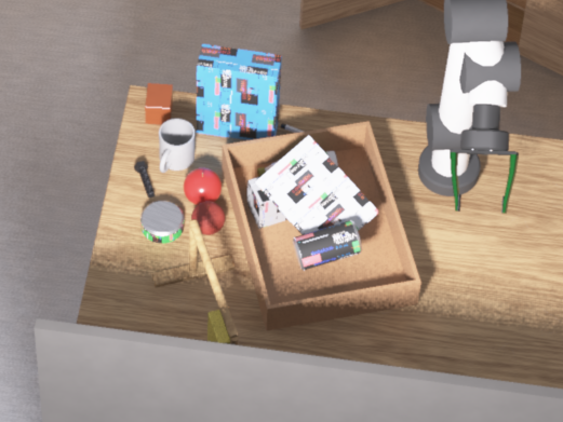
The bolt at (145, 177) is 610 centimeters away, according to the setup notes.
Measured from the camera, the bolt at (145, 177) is 610 centimeters away.
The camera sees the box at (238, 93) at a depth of 607 centimeters.
